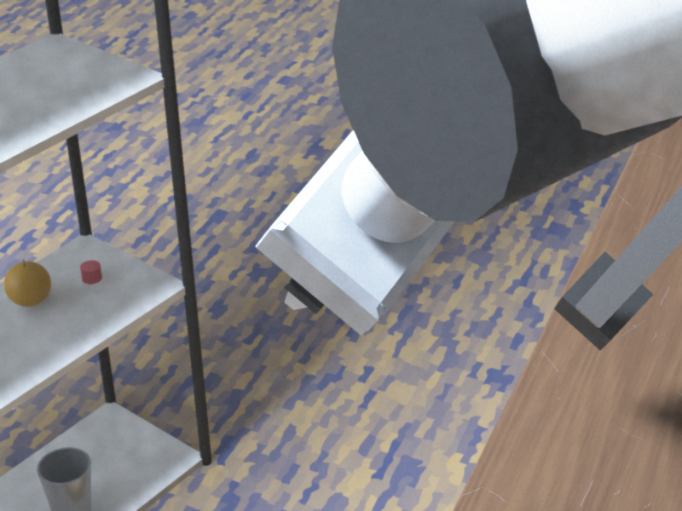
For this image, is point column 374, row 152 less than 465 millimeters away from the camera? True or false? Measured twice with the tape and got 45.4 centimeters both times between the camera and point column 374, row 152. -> True.
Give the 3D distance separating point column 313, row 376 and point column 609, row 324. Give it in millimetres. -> About 1367 millimeters.
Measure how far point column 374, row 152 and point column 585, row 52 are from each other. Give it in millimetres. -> About 94 millimeters.
